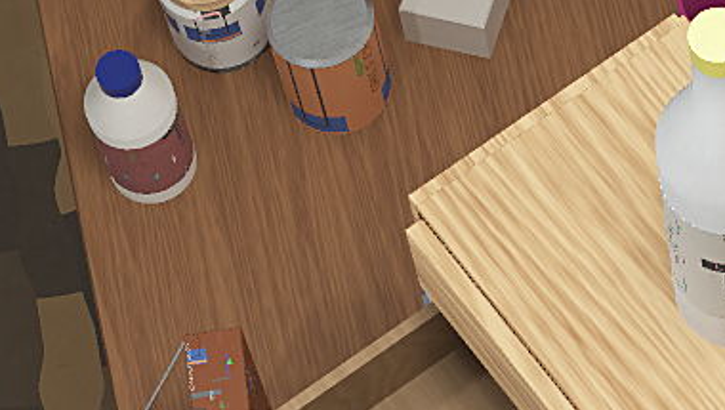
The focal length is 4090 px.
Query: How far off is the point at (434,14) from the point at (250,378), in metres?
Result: Approximately 0.35m.
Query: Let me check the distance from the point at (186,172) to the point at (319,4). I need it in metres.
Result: Approximately 0.16m.
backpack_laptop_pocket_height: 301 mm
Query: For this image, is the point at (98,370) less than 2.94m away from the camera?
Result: No.
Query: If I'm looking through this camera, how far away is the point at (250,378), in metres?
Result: Approximately 2.6m.
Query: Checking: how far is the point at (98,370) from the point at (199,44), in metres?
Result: Approximately 0.99m.
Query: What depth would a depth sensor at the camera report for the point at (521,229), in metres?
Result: Approximately 2.29m.
